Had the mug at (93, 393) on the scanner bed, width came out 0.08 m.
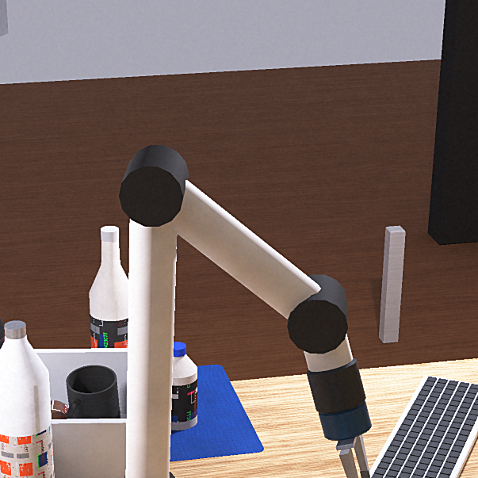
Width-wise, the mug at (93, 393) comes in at 0.08 m.
